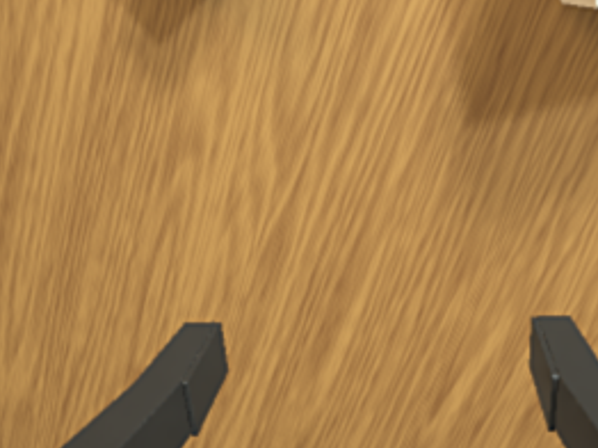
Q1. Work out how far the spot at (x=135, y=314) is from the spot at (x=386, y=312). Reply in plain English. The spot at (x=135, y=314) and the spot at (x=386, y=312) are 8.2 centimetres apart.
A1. Measured point to point, the spot at (x=135, y=314) and the spot at (x=386, y=312) are 8.2 centimetres apart.

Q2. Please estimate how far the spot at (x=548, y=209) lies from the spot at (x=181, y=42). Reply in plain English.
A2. Measured point to point, the spot at (x=548, y=209) and the spot at (x=181, y=42) are 11.6 centimetres apart.

